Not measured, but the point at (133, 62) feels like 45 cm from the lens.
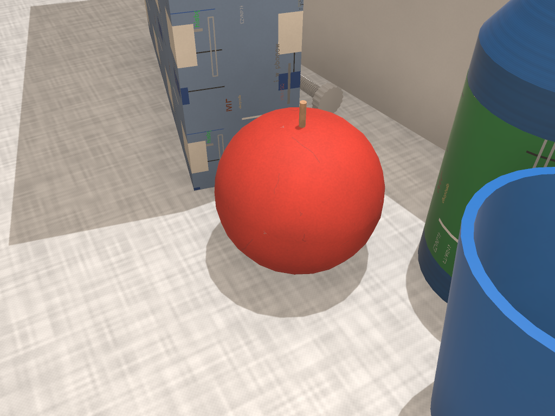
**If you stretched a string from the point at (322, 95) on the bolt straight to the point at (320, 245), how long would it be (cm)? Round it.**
14

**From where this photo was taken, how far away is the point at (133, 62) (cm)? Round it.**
36

